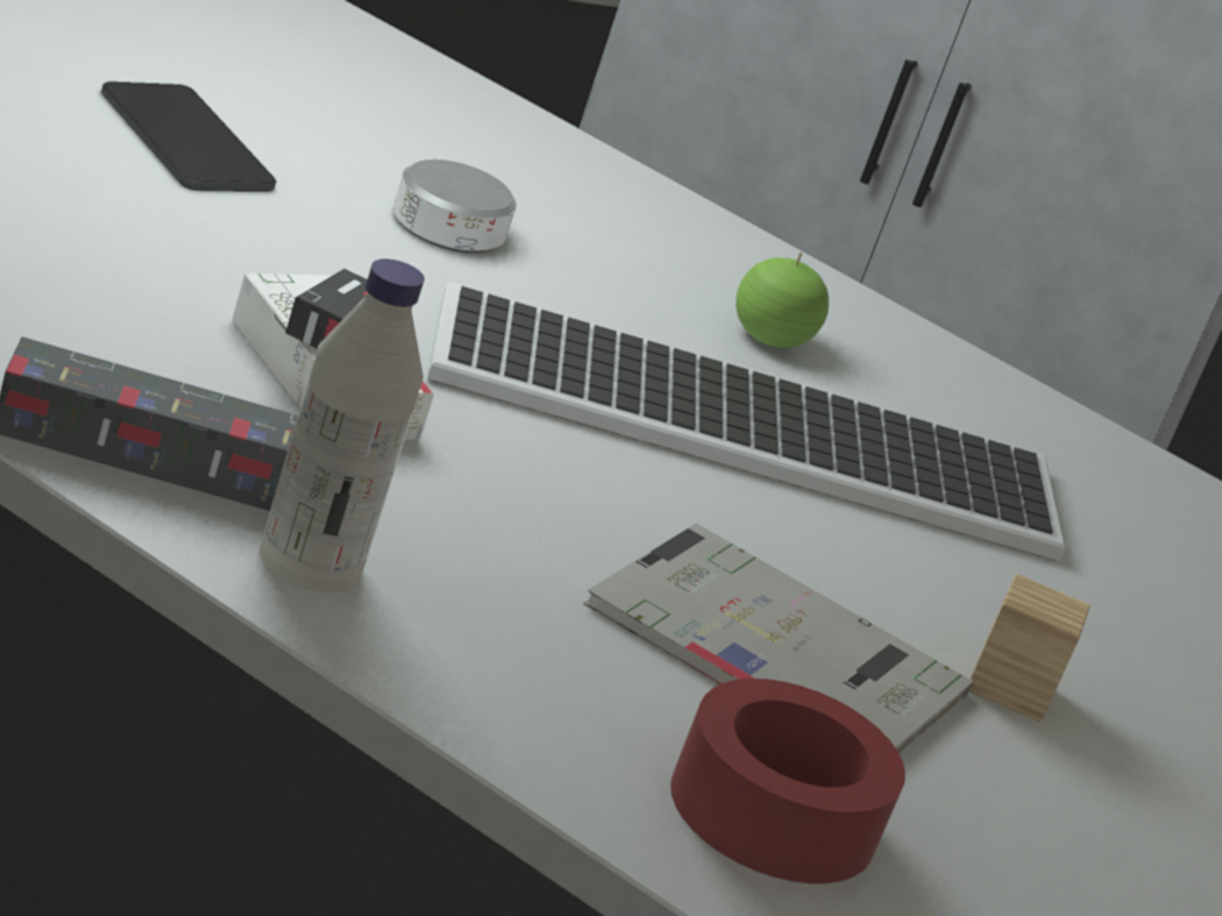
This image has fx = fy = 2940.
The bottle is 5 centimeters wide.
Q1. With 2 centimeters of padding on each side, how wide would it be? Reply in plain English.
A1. It works out to 9 centimeters.

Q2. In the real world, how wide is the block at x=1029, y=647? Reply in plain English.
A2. The span of the block at x=1029, y=647 from edge to edge is 4 centimeters.

